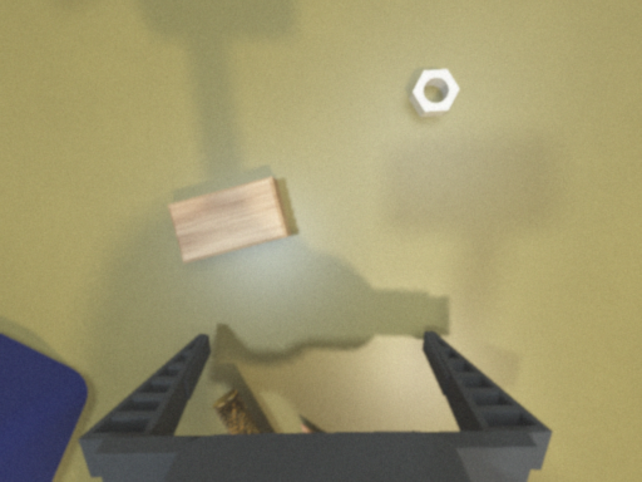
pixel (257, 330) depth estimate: 15.9 cm.
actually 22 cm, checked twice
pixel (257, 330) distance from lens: 22 cm.
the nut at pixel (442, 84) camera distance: 20 cm.
